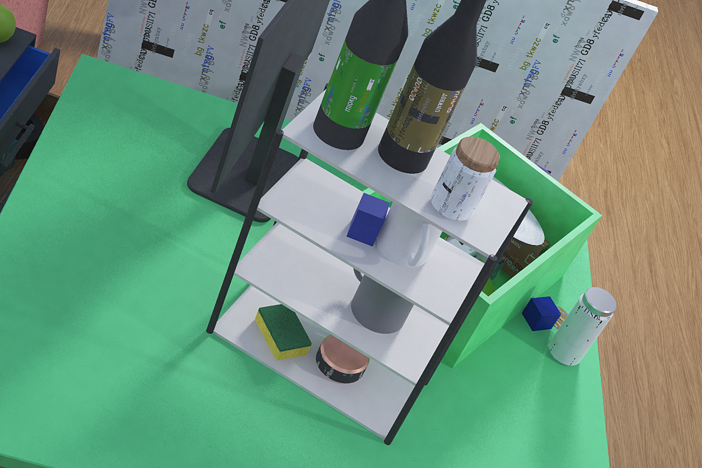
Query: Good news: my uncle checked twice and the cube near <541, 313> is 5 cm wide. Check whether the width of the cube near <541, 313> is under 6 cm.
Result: yep
